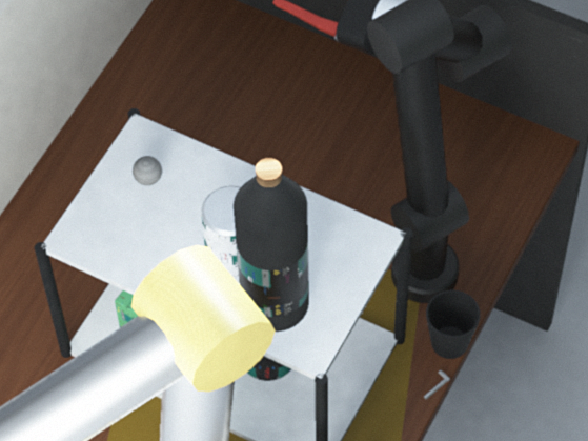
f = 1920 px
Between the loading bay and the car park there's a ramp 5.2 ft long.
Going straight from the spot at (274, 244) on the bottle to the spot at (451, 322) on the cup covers 1.9 ft.
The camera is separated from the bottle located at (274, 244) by 7.4 ft.
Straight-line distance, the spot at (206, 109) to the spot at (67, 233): 1.7 ft.
